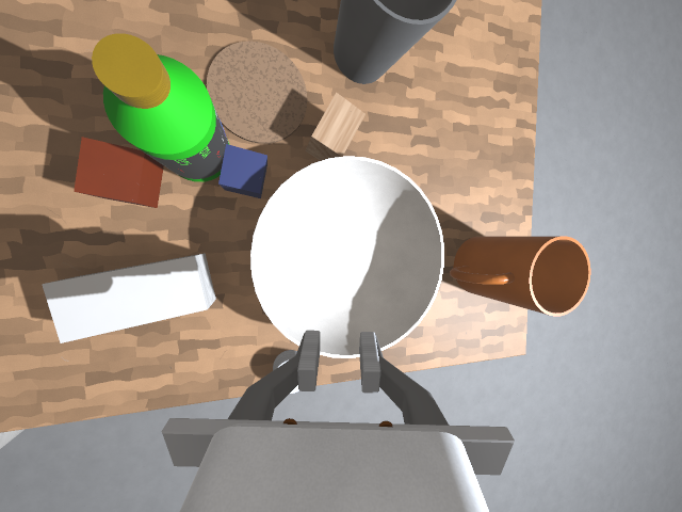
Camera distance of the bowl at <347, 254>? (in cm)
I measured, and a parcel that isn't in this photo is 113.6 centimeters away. 31.4
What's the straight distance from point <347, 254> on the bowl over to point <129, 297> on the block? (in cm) 20.6
